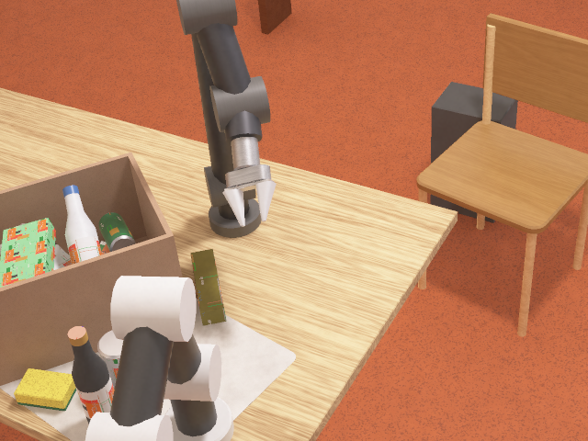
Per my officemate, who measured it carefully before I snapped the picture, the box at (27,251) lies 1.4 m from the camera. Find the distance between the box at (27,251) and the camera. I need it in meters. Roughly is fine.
1.4
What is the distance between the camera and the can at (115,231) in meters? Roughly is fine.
1.5
